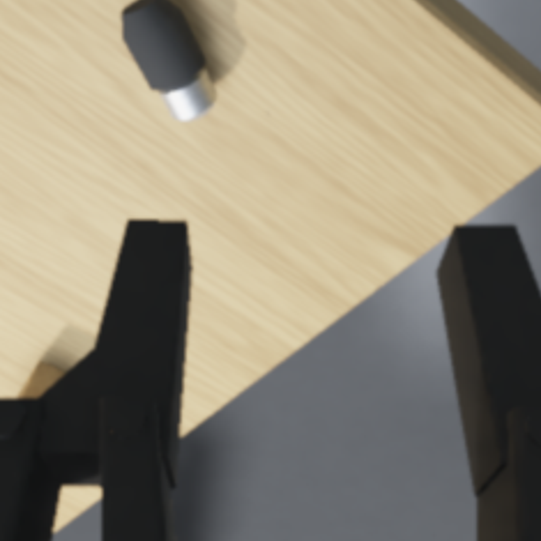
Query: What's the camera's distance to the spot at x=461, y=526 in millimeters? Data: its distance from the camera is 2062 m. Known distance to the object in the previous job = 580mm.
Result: About 2062mm, going by the photo. Is 2062 m a typo?
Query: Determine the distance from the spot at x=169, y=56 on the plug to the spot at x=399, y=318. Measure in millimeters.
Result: approx. 1417mm
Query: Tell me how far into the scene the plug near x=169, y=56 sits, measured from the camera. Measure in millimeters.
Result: approx. 199mm
